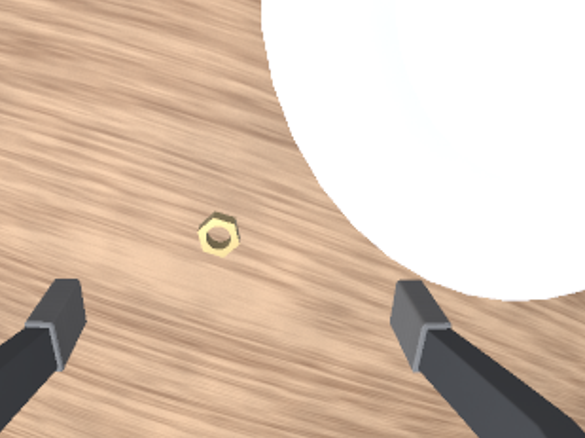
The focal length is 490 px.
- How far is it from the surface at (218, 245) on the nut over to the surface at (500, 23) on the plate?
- The distance is about 154 mm.
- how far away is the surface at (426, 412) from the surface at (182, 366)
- Somewhere around 140 mm.
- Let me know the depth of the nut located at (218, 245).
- About 211 mm from the camera.
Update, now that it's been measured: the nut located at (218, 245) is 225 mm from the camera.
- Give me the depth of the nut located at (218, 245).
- The camera is 225 mm from the nut located at (218, 245).
